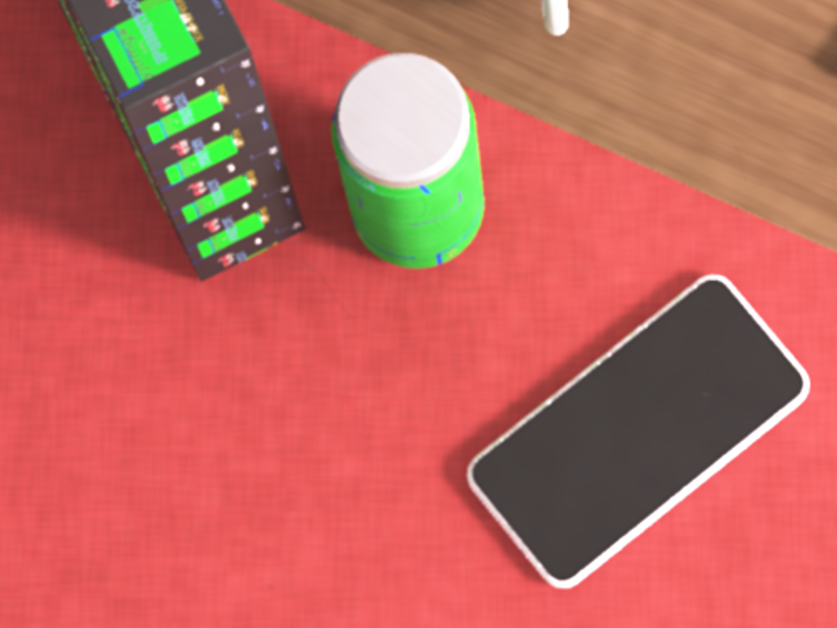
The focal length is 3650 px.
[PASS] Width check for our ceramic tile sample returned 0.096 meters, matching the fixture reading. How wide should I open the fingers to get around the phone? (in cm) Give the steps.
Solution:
Depth ~ 163.3 cm
Opposite edges: (588, 368), (687, 491)
Span in pixels = sqrt((687 - 588)**2 + (491 - 368)**2) = 158 px
Real span = depth * span in pixels / focal length = 163.3 * 158 / 3650 = 7.1 cm
